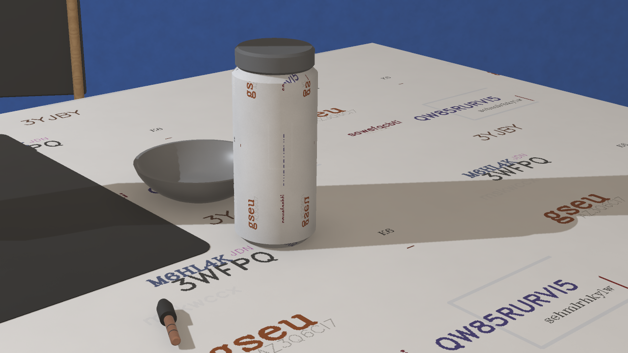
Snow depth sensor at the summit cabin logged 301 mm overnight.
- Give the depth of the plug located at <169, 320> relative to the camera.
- 609 mm
